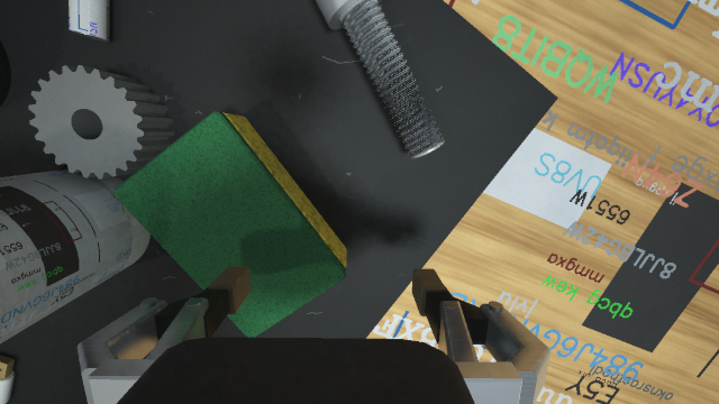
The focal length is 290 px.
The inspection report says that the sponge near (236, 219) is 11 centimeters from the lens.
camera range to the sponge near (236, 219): 11 centimeters
